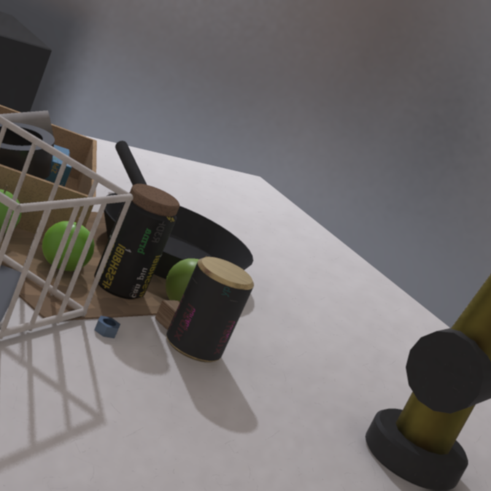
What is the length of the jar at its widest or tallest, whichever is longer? The span of the jar along its longest direction is 5.7 inches.
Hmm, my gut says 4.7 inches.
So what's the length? The overall length of the jar works out to 5.7 inches.
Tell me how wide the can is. The physical width of the can comes out to 2.9 inches.
